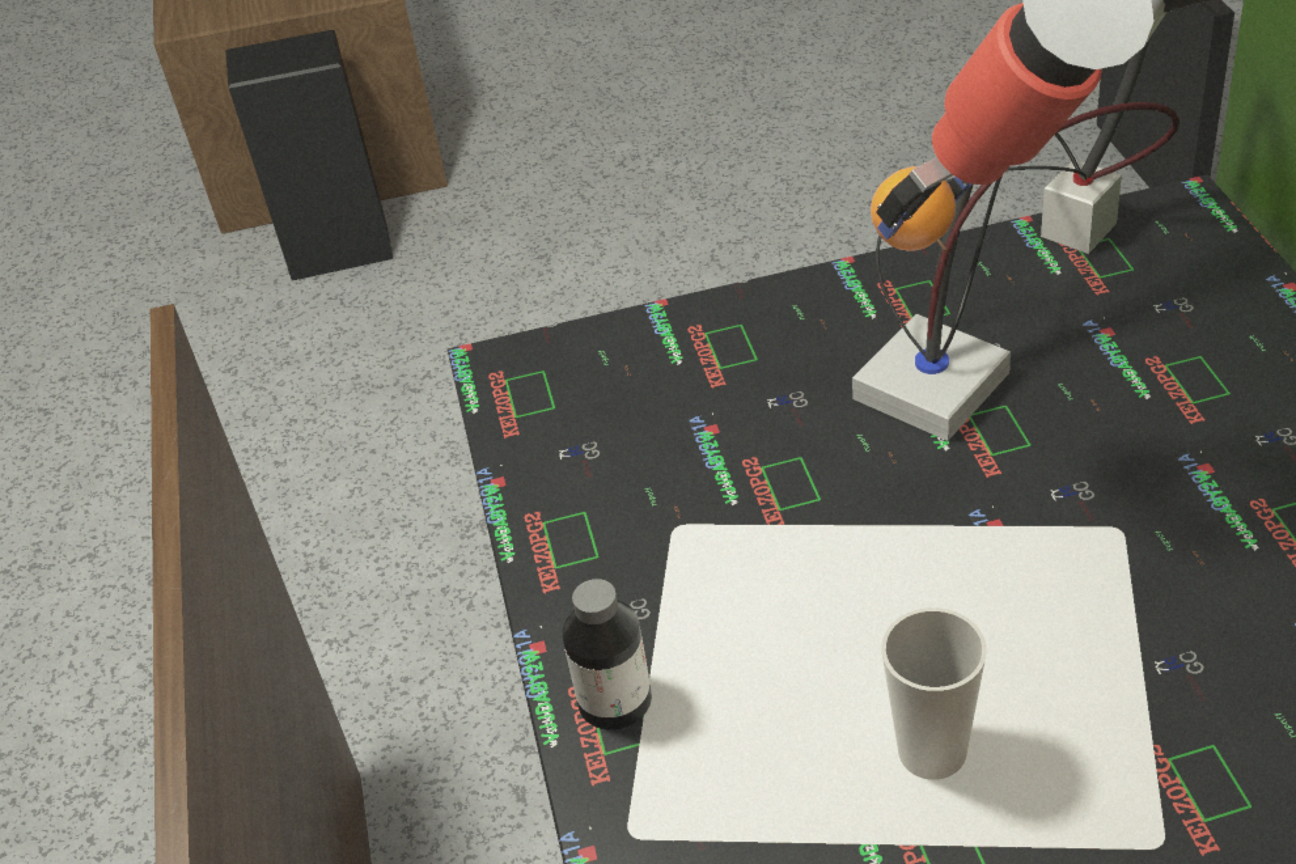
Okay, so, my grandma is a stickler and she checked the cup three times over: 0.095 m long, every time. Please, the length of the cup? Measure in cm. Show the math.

Physical span ≈ 9.5 cm (as stated)
No estimate is needed, so the answer is 9.5 cm.
